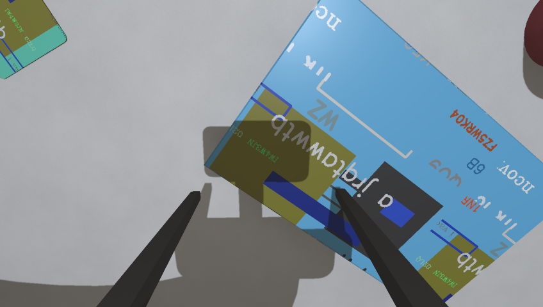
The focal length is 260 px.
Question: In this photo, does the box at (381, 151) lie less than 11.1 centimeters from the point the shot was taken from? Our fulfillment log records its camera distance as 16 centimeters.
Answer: No

